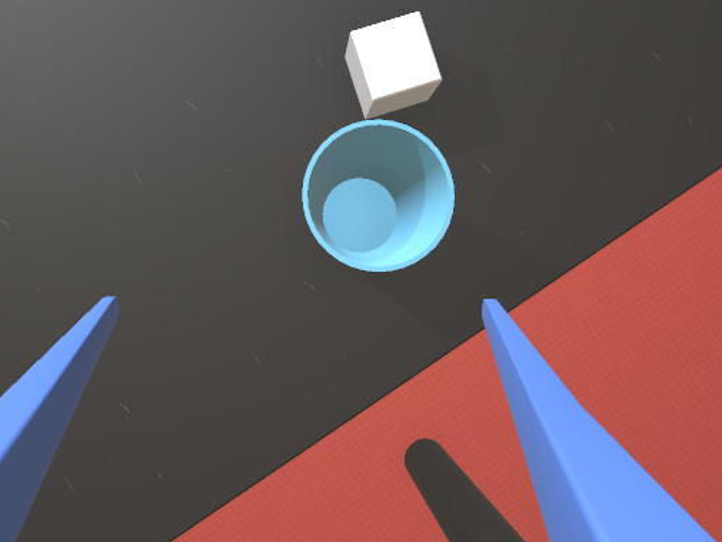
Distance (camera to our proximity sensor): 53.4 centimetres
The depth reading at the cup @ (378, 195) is 46.5 centimetres.
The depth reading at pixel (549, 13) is 48.5 centimetres.
